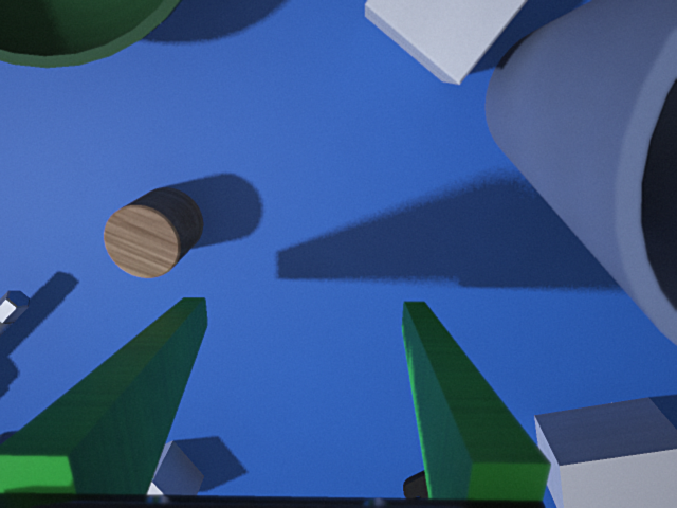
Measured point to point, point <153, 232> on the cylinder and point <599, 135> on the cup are 5.2 inches apart.
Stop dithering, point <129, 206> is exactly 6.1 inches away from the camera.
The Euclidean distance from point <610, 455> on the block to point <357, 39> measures 6.8 inches.
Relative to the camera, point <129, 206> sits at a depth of 6.1 inches.
